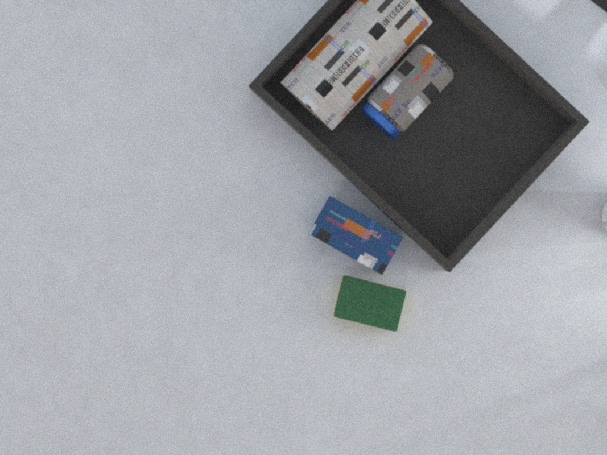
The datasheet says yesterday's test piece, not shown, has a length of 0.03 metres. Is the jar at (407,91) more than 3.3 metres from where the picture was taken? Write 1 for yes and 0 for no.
0
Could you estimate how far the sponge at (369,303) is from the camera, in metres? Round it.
Approximately 2.9 metres.
